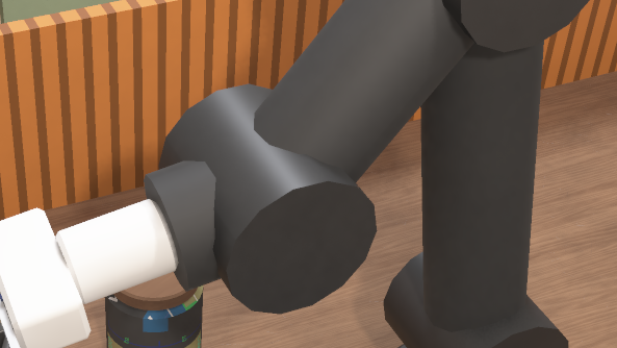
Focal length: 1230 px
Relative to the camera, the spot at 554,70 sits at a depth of 1517 mm.
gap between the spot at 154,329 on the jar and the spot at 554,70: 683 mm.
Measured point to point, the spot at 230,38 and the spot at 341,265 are 511 mm apart.
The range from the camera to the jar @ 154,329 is 1047 mm.
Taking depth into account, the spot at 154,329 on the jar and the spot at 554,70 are 683 mm apart.
